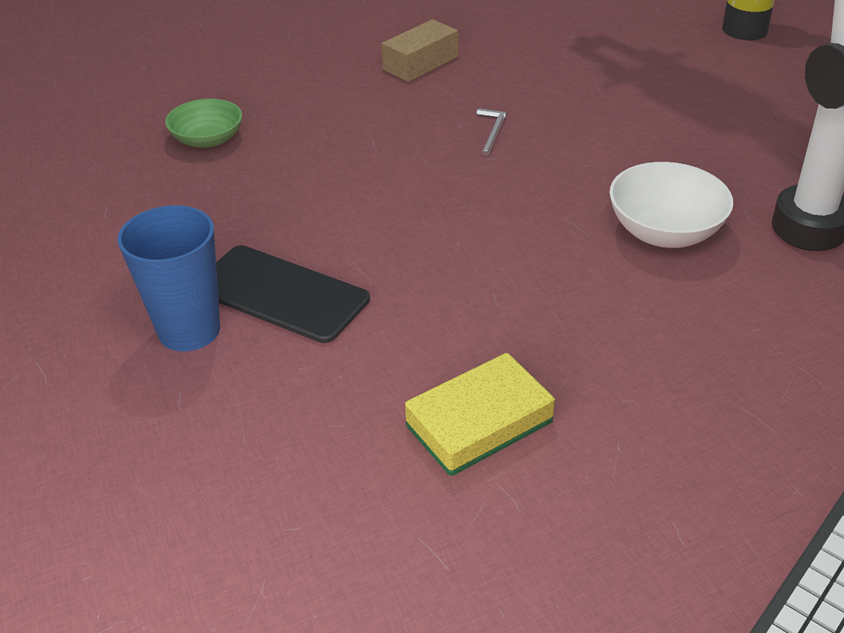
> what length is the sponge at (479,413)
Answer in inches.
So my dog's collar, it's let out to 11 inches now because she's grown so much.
4.2
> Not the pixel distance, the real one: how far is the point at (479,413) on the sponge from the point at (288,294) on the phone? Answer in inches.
9.5
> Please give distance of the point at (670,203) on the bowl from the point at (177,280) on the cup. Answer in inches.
19.7
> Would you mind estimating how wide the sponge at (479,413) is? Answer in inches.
2.8
